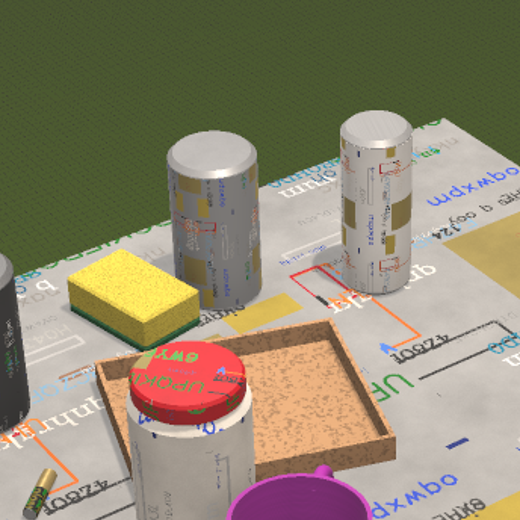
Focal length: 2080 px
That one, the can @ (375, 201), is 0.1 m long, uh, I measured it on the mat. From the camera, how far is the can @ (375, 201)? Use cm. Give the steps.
Actual size ≈ 10.0 cm (given)
Edges: (376, 111), (376, 294)
Apparent size = 294 − 111 = 183 px
Depth = focal length × actual size / apparent size = 2080 × 10.0 / 183 = 113.7 cm
